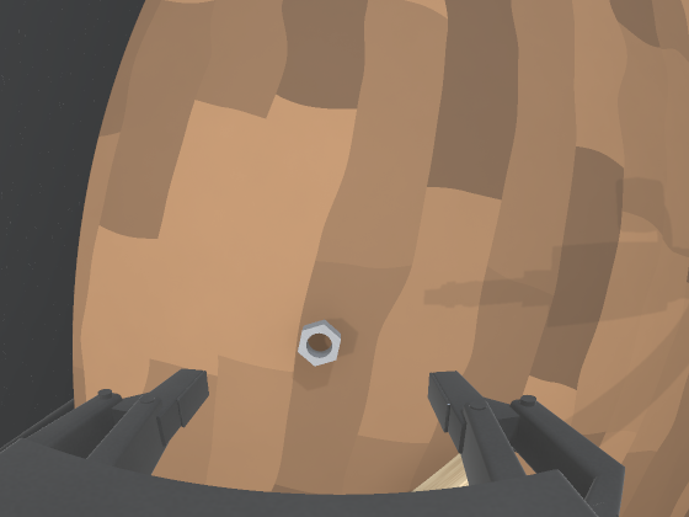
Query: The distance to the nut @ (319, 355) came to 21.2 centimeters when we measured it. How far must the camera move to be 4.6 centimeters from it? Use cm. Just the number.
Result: 16.6
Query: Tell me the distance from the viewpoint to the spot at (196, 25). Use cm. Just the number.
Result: 20.1
